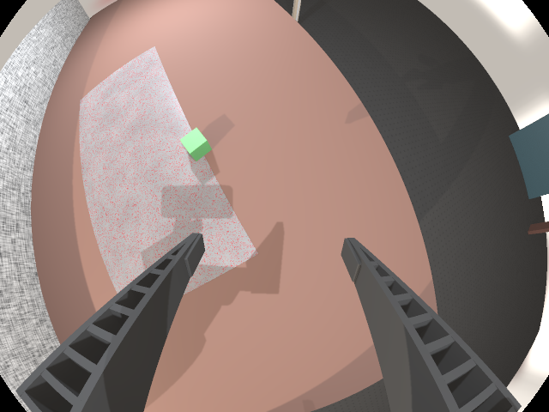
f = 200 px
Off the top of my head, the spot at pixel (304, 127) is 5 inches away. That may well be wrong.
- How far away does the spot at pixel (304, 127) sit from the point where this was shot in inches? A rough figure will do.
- Around 11 inches
